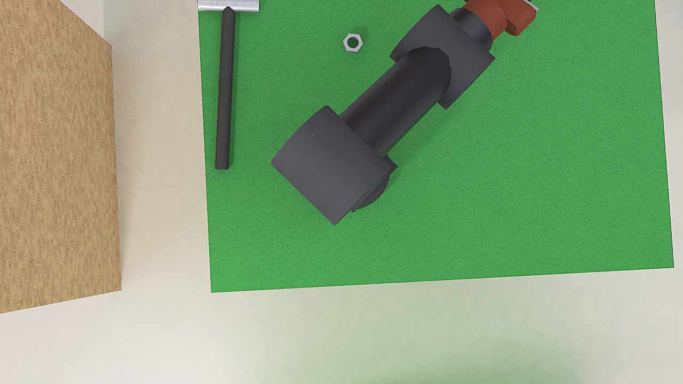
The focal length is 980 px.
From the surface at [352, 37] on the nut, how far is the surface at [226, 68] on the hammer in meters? About 0.24 meters
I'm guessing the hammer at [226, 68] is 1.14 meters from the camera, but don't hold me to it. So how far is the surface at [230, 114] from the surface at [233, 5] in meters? About 0.2 meters
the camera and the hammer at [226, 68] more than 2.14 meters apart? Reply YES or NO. NO
